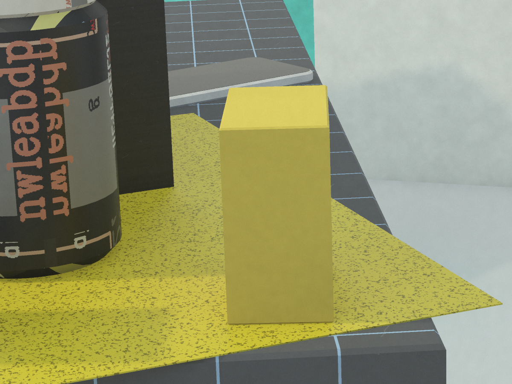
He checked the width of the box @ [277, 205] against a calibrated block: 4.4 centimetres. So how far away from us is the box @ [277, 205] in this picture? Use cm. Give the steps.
True size = 4.4 cm (given)
Edge pixels: (222, 206), (330, 203)
Size in pixels = √((330 − 222)² + (206 − 203)²) = 108 px
Focal length ≈ 1490 px
Distance from the camera = focal length × true size ÷ size in pixels = 1490 × 4.4 ÷ 108 = 60.7 cm
